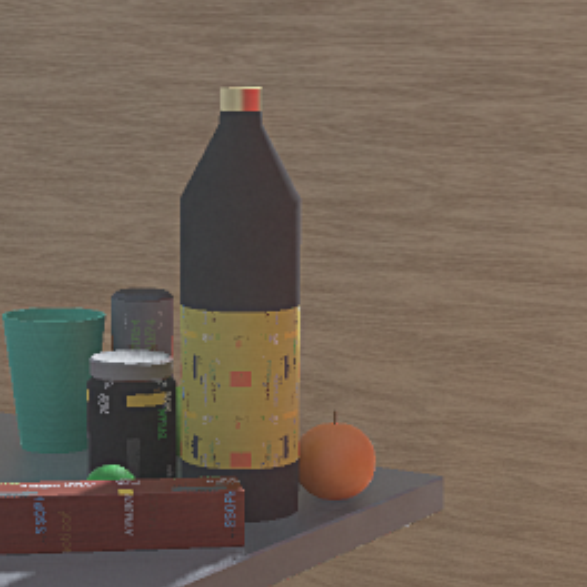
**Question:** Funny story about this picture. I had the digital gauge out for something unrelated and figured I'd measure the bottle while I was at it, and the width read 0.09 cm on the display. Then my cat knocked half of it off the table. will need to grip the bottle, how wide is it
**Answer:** 0.09 cm can't be right. It looks like about 0.09 m.

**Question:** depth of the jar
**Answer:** Roughly 1.41 m.

